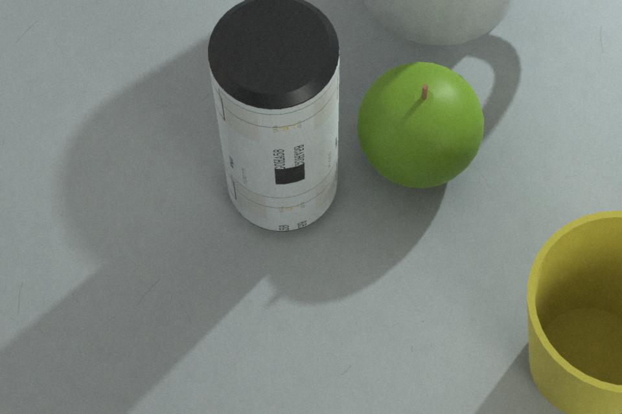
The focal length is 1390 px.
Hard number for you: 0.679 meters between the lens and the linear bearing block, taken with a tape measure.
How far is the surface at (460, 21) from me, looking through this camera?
0.691 meters or so.
